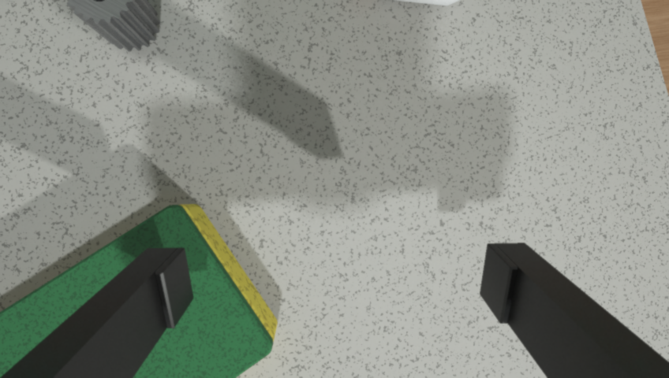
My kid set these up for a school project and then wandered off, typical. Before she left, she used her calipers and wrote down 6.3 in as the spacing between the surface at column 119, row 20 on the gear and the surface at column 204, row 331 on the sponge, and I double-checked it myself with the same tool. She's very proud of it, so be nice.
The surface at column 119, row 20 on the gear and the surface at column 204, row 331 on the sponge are 6.3 in apart.
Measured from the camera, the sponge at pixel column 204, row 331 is 6 in away.
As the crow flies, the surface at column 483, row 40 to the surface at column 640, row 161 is 5.3 in.
